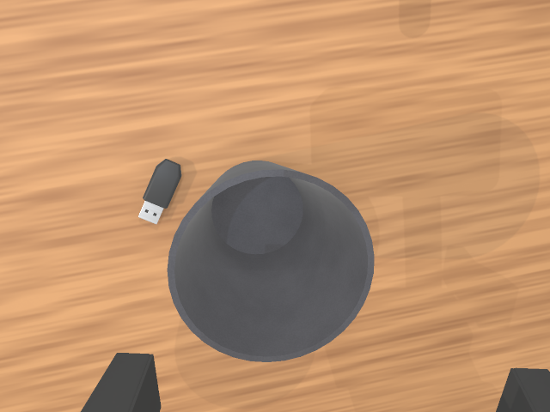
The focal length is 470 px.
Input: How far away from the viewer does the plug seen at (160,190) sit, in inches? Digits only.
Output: 11.2
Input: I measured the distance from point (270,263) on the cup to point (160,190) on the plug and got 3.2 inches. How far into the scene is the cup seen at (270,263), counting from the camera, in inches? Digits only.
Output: 11.6
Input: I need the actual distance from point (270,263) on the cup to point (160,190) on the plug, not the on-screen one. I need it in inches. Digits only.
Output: 3.2
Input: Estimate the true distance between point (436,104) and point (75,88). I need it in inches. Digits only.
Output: 8.6
